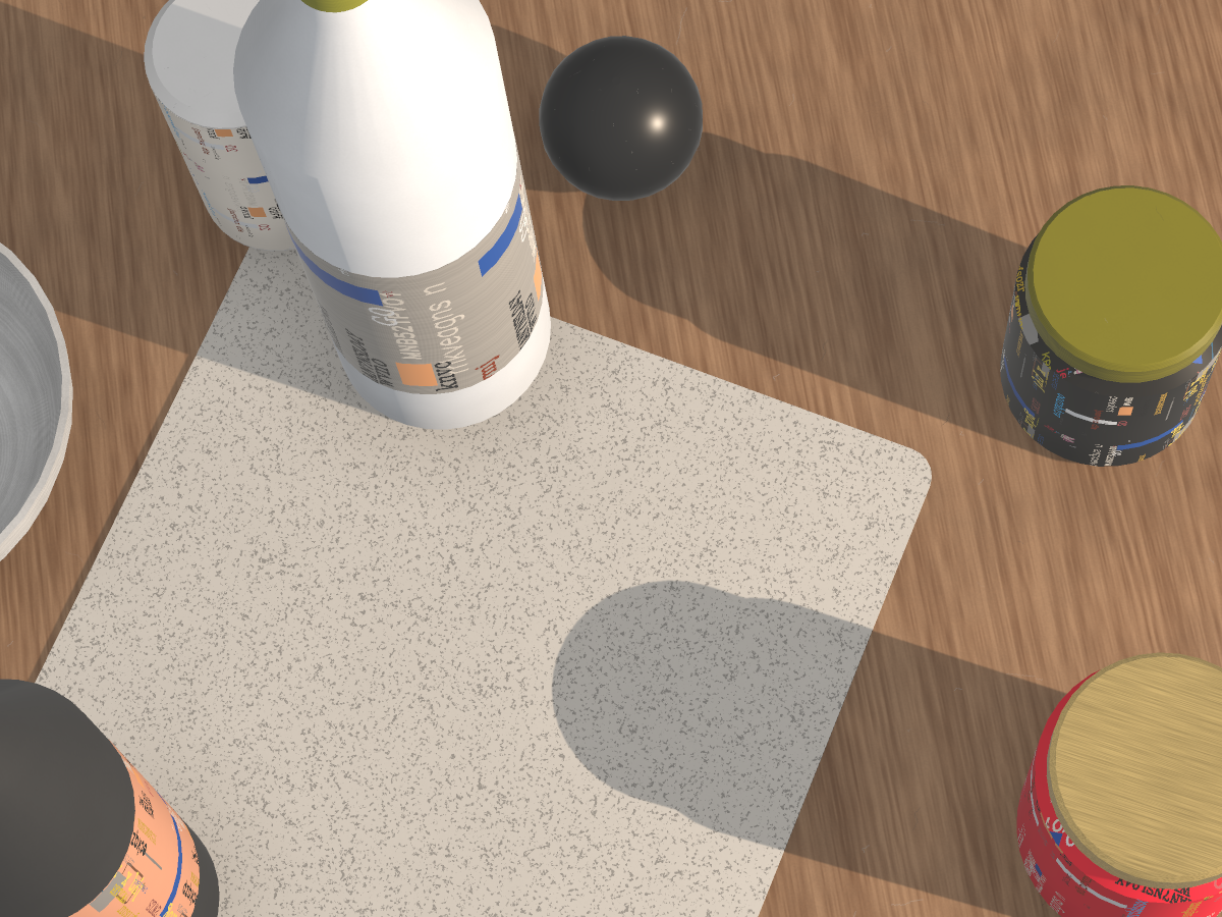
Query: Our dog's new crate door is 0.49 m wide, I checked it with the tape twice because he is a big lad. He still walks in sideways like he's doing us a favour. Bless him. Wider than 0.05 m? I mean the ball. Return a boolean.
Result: True
